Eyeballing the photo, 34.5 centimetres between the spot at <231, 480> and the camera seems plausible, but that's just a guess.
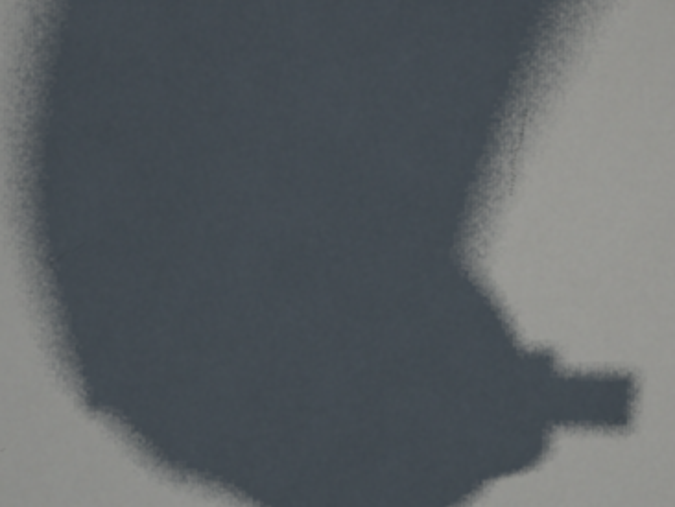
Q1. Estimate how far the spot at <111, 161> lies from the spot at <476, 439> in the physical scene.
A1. Roughly 8.6 centimetres in a straight line.

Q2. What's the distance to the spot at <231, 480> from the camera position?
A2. About 21.4 centimetres from the camera.

